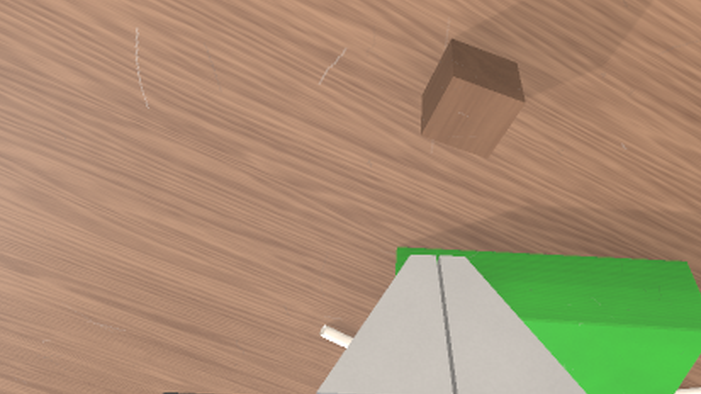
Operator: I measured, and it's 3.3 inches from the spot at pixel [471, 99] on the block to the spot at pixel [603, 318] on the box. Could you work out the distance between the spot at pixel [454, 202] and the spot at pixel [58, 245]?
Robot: About 5.8 inches
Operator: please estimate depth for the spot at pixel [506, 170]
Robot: About 6.5 inches
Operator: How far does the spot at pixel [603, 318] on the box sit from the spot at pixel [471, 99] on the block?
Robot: 3.3 inches
